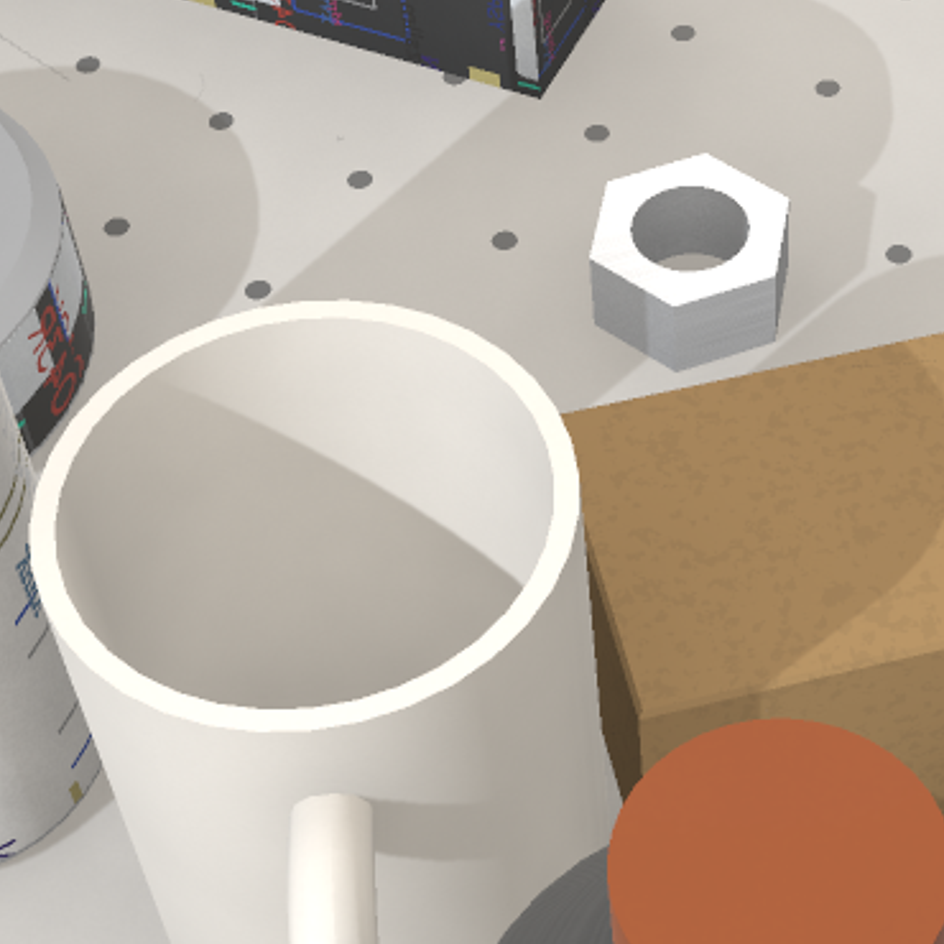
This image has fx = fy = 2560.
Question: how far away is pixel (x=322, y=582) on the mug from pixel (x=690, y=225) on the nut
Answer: 12.2 cm.

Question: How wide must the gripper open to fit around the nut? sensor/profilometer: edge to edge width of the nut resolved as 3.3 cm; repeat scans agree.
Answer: 3.3 cm.

